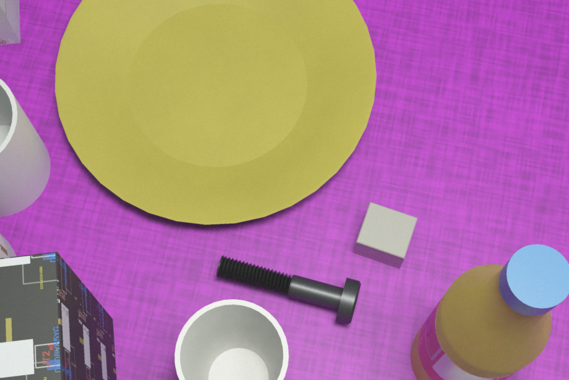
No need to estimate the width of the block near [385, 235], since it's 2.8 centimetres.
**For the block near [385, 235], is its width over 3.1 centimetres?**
no

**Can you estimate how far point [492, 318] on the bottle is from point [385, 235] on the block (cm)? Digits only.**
14.9

